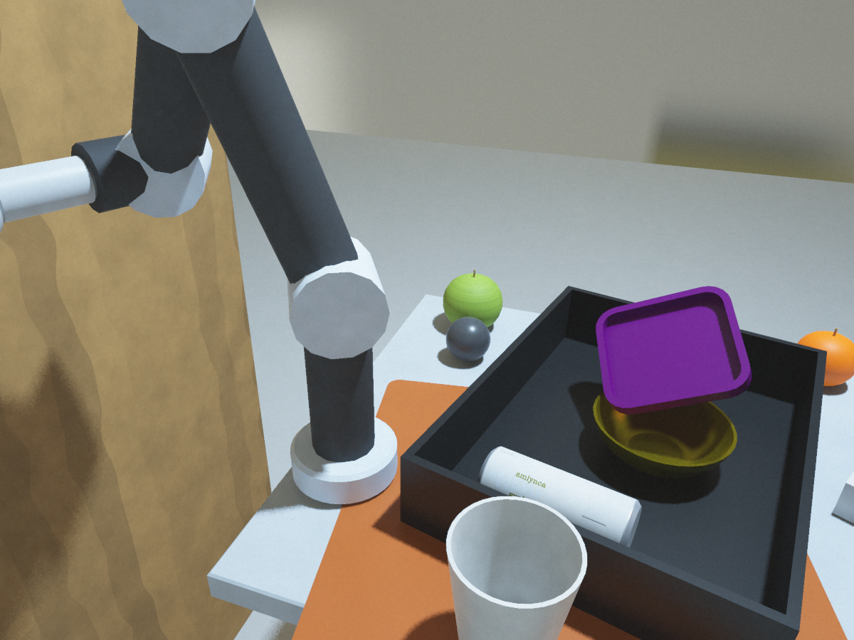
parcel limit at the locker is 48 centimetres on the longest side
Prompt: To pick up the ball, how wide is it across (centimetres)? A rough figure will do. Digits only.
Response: 5

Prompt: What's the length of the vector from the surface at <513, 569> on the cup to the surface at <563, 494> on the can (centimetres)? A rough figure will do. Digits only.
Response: 9

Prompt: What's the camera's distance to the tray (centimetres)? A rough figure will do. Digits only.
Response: 65

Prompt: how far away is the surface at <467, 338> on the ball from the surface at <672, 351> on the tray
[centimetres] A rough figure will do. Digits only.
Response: 23

